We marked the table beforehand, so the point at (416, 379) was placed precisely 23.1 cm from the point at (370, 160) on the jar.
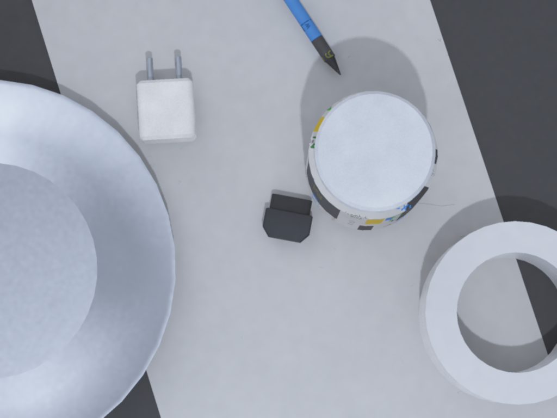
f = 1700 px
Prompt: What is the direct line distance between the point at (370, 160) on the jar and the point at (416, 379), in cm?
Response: 23.1 cm

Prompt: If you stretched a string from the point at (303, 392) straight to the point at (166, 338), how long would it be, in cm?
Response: 13 cm

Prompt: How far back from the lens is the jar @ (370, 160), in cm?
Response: 136.9 cm

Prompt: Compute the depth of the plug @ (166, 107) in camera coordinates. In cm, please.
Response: 148.4 cm

